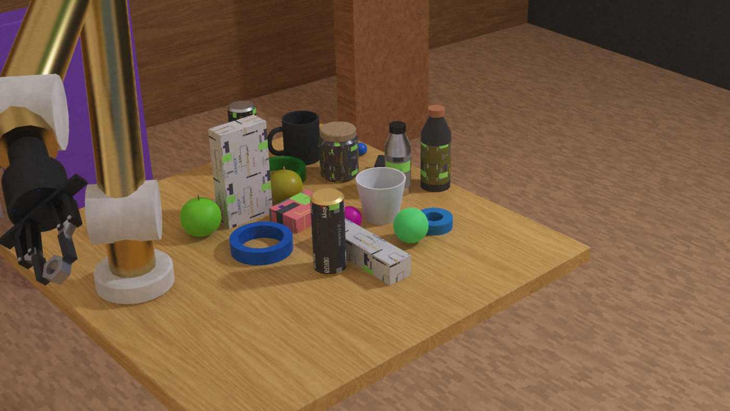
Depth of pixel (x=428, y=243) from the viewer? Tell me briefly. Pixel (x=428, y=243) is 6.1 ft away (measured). According to the information above, 6.1 ft.
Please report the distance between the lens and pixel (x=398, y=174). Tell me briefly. 6.4 ft from the camera.
